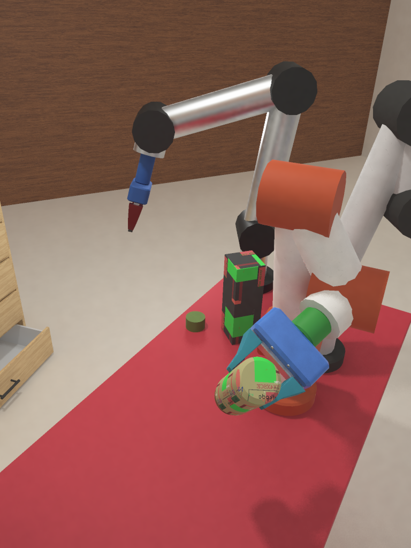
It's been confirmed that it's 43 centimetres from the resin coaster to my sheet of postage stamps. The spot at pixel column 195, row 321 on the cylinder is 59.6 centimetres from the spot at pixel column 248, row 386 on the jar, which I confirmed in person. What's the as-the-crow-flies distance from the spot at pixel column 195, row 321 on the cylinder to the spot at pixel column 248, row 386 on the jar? You said it's 59.6 centimetres.
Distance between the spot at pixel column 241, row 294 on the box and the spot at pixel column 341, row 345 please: It comes to 26.7 centimetres.
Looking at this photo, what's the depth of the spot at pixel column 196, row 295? The depth is 258.1 centimetres.
